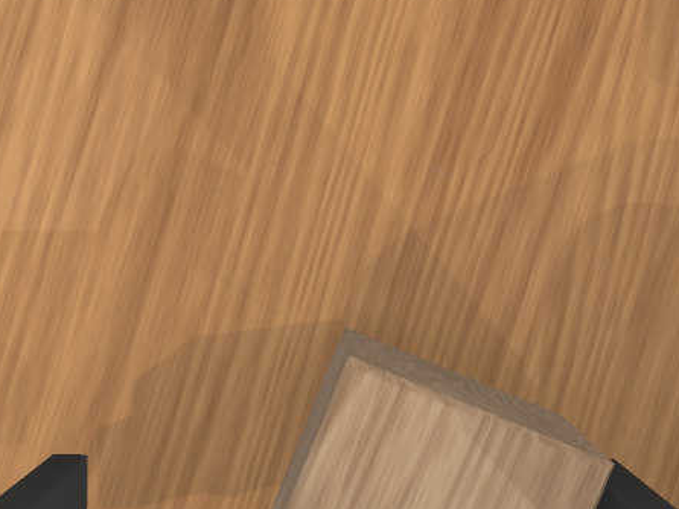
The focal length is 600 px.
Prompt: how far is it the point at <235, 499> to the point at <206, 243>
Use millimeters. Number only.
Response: 63

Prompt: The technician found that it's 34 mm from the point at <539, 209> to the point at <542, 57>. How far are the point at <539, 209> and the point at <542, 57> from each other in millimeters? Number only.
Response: 34

